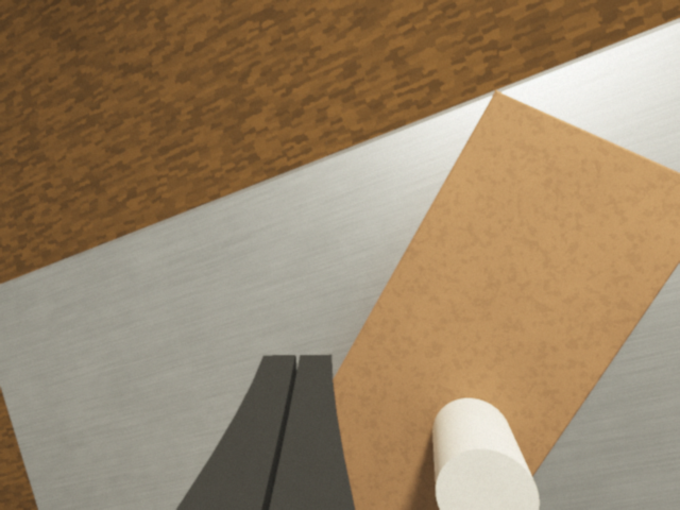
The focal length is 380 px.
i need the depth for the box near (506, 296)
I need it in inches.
roughly 4.4 inches
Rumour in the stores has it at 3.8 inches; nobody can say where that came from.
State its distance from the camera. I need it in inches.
roughly 4.4 inches
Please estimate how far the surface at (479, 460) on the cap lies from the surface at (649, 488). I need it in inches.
roughly 3.8 inches
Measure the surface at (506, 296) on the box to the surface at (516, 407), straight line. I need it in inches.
roughly 1.3 inches
